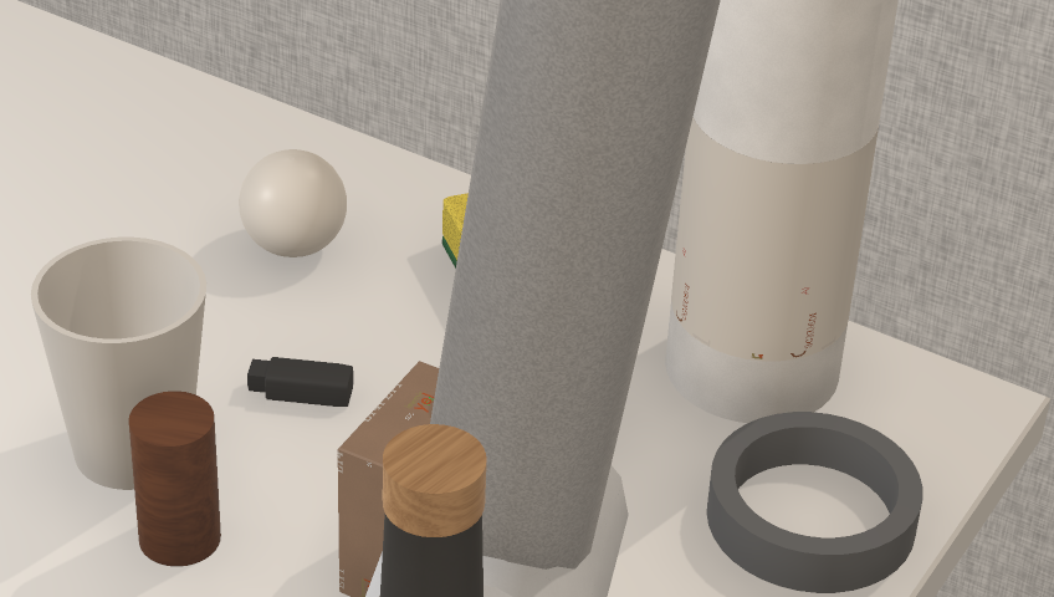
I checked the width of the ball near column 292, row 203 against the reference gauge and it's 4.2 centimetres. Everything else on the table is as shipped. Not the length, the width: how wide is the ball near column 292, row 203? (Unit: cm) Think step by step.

Actual size = 4.2 cm (from the question)
Answer: 4.2 cm
